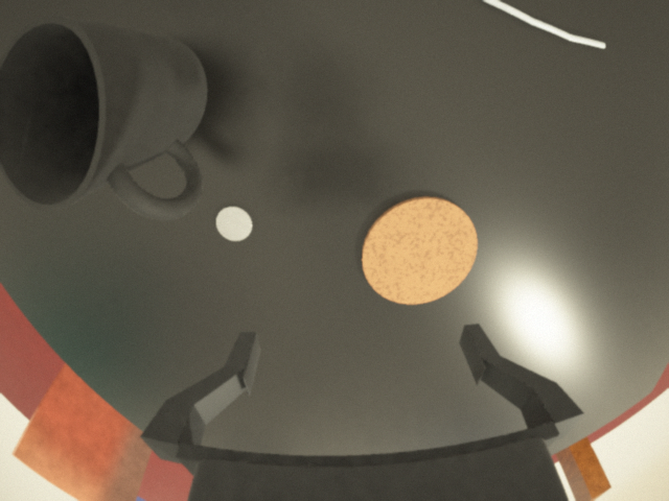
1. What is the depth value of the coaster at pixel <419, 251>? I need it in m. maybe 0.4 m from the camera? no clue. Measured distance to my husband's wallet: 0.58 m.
0.22 m
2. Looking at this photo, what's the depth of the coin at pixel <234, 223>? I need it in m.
0.208 m
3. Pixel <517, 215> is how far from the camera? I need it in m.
0.212 m
